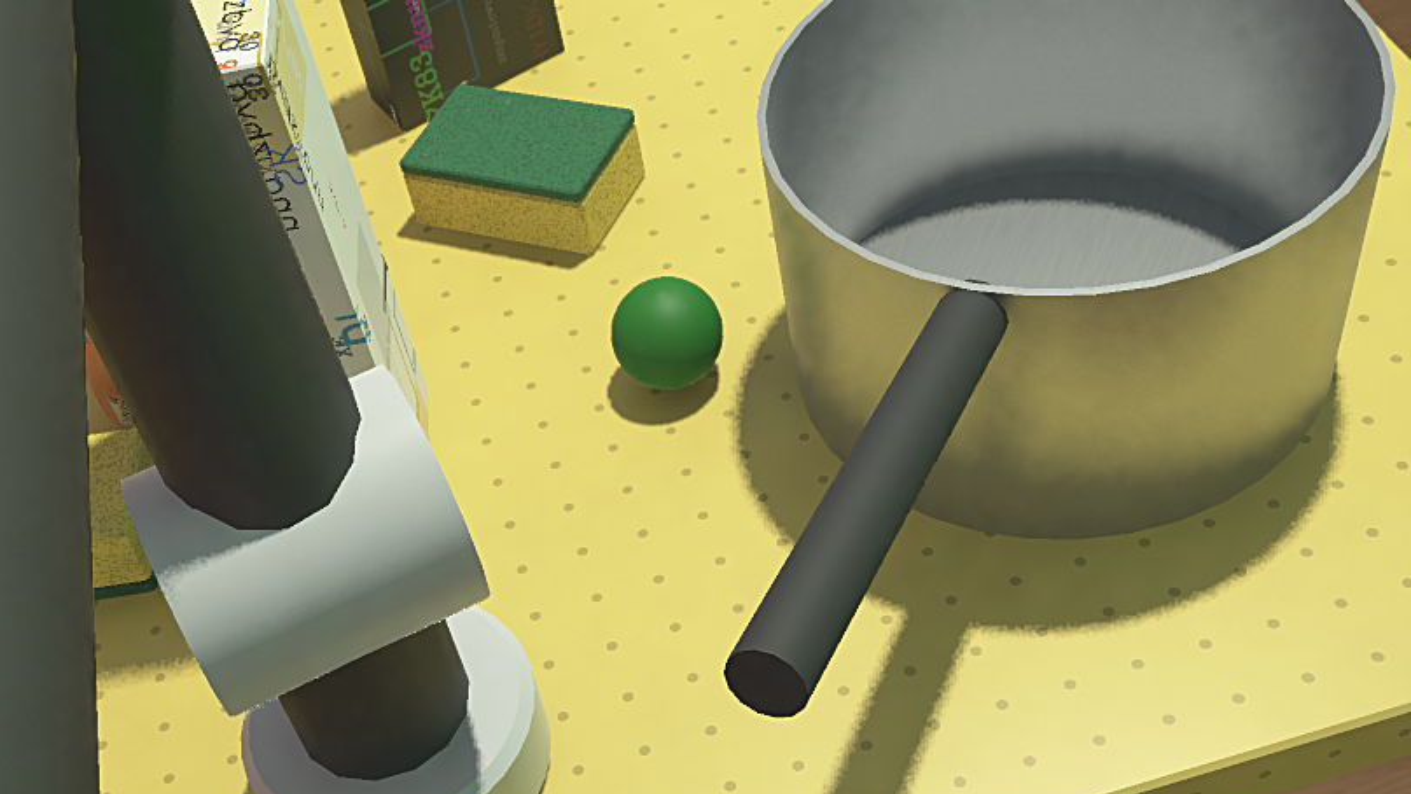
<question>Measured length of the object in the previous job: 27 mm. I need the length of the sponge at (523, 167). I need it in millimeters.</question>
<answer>~98 mm</answer>
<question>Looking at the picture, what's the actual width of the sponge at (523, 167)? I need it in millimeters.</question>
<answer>~64 mm</answer>
